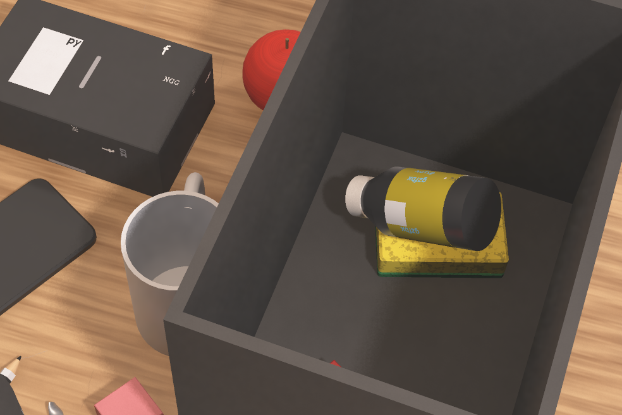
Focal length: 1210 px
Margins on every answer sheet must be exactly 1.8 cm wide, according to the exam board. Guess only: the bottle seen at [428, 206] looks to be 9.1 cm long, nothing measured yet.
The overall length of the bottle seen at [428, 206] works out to 11.2 cm.
